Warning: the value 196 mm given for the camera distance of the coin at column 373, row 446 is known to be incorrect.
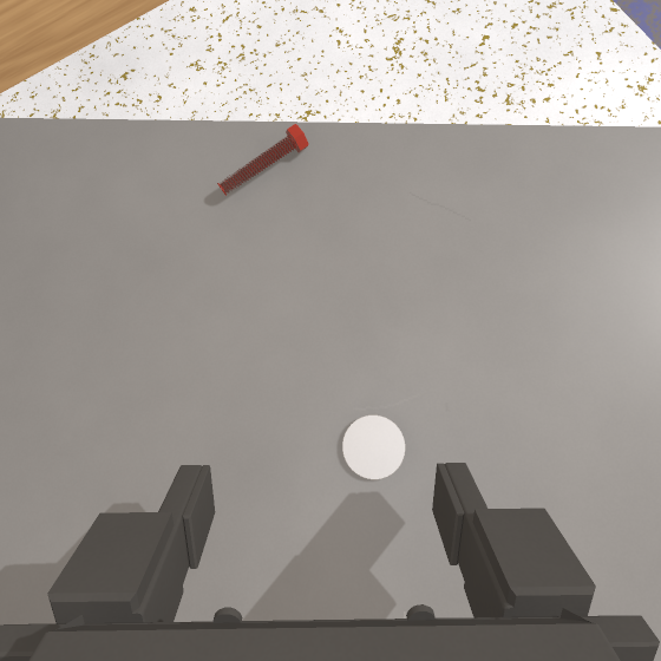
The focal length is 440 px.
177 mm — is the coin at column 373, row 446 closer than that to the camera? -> Yes
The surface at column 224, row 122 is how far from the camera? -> I'd say 188 mm.
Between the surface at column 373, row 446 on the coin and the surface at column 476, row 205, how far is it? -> It's about 98 mm.
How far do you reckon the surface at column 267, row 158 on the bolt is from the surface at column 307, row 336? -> Looks like 73 mm.
